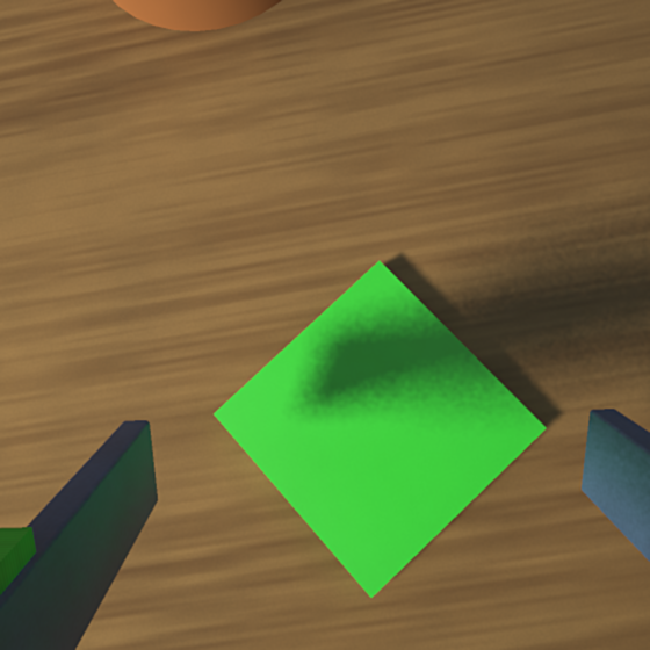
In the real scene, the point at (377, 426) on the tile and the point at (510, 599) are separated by 2.7 inches, point to point.
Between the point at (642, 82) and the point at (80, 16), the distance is 8.6 inches.
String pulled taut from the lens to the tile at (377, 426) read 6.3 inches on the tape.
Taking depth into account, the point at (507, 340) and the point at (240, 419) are 3.7 inches apart.
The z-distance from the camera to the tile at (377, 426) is 6.3 inches.
